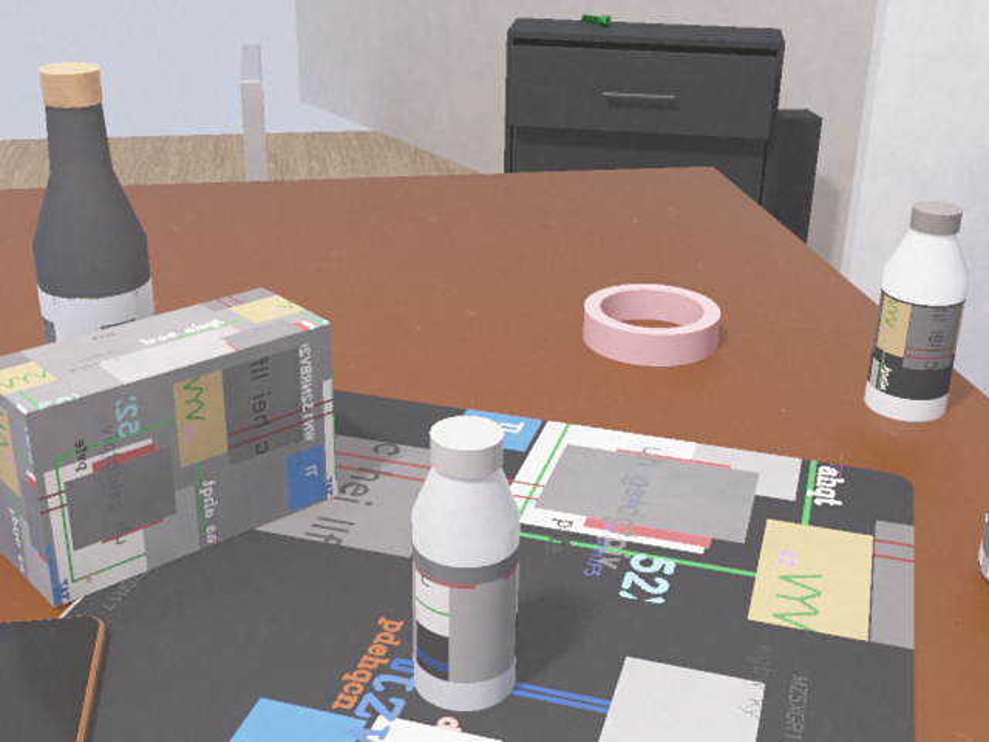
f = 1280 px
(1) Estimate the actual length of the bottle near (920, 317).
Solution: 0.14 meters
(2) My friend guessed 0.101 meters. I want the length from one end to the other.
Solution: 0.14 meters
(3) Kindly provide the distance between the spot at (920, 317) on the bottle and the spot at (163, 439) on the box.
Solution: 0.463 meters
